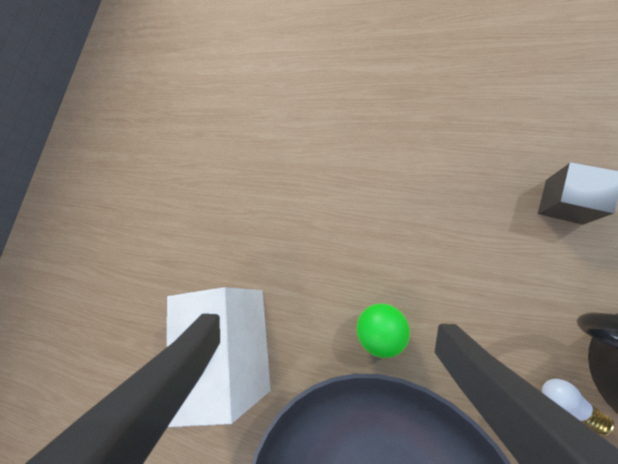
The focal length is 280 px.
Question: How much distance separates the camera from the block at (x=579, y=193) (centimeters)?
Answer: 21.1 cm.

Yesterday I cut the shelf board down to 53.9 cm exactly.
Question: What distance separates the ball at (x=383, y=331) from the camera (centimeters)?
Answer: The depth is 21.3 cm.

